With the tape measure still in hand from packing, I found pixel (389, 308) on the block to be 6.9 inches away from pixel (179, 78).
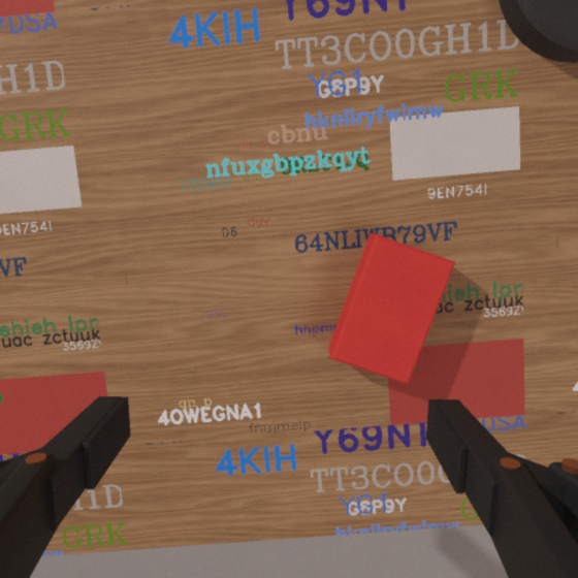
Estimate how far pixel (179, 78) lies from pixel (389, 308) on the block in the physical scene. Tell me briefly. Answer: From pixel (389, 308) on the block to pixel (179, 78) it is 6.9 inches.
